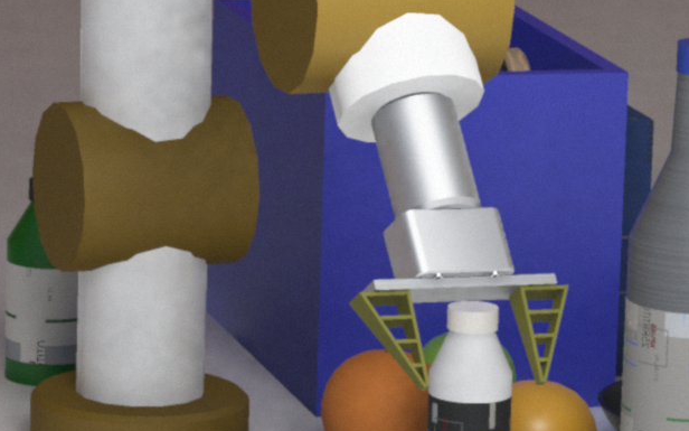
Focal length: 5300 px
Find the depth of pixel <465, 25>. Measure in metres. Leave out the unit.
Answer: 2.83
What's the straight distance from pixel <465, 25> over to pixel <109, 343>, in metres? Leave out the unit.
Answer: 0.51
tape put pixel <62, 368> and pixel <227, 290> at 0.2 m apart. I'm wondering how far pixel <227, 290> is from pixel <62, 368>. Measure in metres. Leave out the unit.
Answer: 0.2
